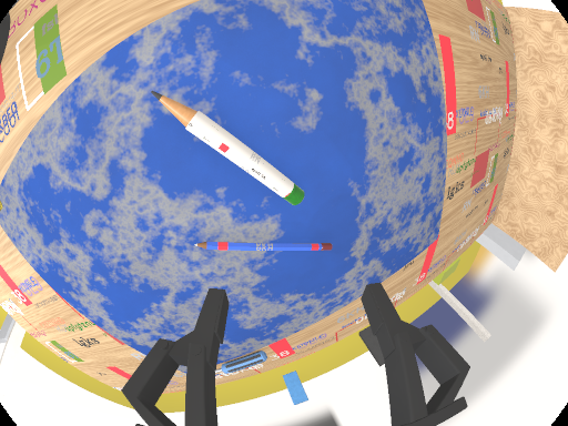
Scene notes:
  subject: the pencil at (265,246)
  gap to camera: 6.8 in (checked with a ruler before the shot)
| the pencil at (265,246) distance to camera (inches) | 6.8 |
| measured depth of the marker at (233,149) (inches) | 4.8 |
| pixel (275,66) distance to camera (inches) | 4.5 |
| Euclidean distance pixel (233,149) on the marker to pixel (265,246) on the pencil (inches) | 3.4 |
